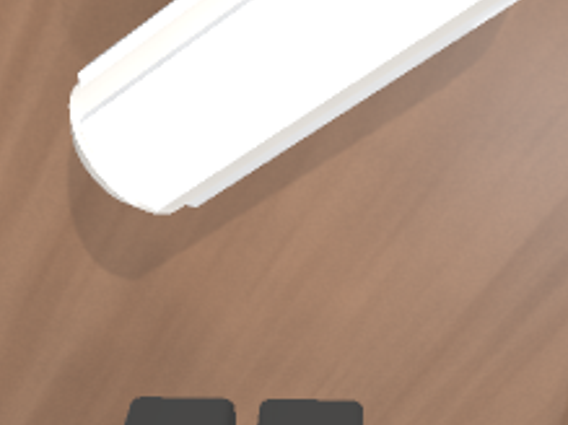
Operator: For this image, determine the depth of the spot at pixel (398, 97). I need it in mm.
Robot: Depth: 137 millimetres.
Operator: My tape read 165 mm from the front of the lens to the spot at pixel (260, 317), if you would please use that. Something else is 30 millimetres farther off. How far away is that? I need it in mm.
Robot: Going by the figure you gave, it's 195 millimetres.
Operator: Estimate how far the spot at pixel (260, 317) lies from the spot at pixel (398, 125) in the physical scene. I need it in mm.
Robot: It comes to 46 millimetres.
